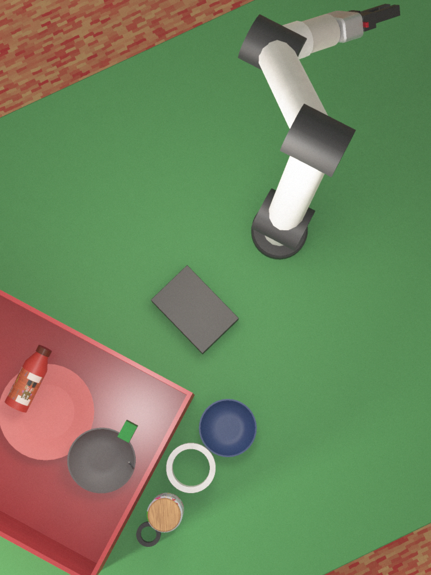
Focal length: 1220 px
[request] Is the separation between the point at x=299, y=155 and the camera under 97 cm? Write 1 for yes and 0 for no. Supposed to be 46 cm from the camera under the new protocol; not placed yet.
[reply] 0
